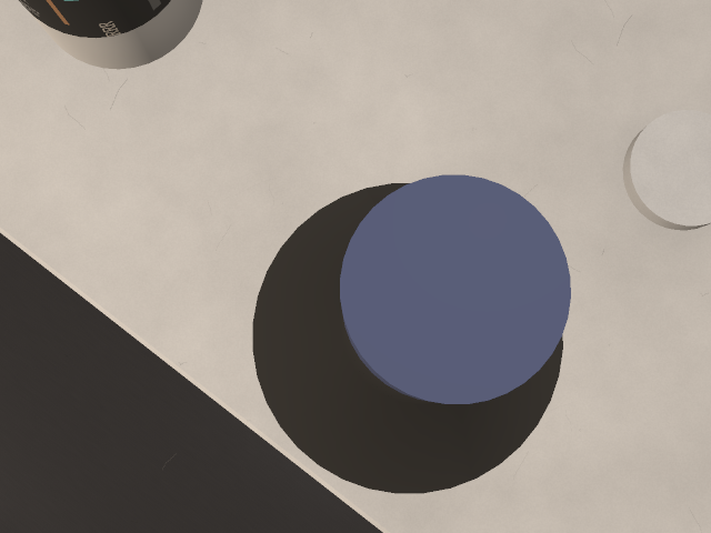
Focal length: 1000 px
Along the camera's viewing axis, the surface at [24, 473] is 1085 mm out.
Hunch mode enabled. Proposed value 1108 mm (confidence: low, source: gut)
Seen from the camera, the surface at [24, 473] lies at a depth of 1085 mm.
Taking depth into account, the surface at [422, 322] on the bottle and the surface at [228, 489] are 995 mm apart.
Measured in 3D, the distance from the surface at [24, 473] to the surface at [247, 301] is 756 mm.
